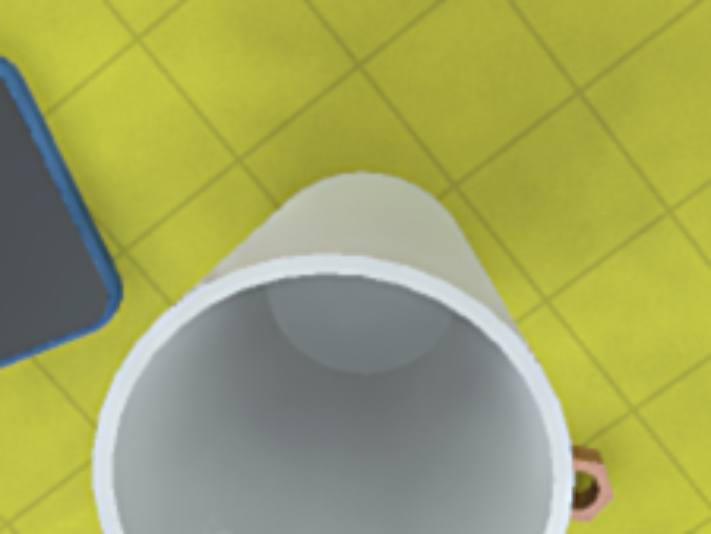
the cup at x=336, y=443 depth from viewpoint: 10.2 inches
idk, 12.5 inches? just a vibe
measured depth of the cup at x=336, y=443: 10.2 inches
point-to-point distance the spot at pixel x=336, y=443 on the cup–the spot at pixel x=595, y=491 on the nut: 3 inches
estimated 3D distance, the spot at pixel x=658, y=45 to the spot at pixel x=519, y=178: 1.8 inches
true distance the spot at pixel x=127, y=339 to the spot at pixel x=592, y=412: 4.6 inches
